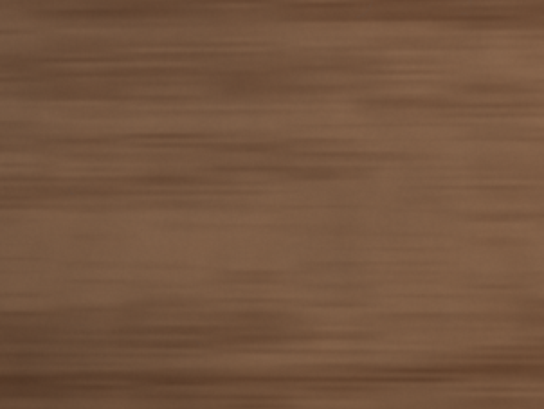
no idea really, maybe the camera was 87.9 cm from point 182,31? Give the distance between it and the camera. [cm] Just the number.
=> 79.2
